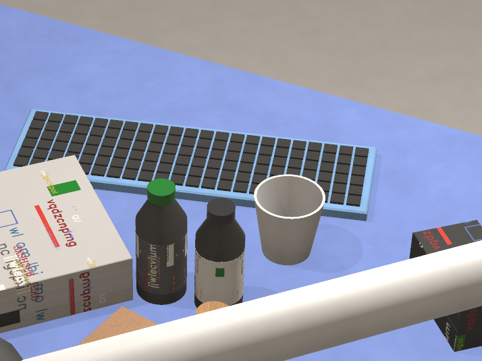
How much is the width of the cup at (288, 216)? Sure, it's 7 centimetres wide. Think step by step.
Physical span = 7.0 cm (as stated)
There's nothing to calculate: the width is 7.0 cm.
